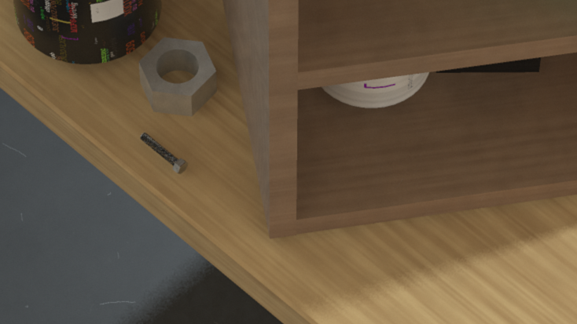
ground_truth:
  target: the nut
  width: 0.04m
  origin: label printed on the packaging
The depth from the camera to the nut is 1.47m.
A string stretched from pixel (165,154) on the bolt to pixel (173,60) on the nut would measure 0.06m.
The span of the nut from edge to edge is 0.04m.
